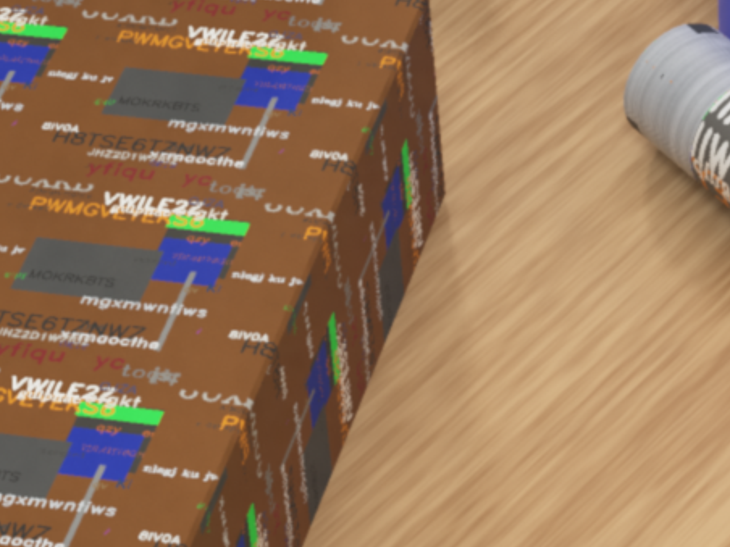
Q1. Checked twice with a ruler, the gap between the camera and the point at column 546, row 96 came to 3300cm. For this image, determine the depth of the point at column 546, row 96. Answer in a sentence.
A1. I think there's been a mix-up: it looks like 87.1cm, not 3300cm.

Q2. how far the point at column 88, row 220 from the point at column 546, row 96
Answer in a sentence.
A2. I get 13.7cm.

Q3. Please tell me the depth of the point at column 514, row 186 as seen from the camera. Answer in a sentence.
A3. I'd say 84.8cm.

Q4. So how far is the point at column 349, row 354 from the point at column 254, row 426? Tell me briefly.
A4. Approximately 6.1cm.

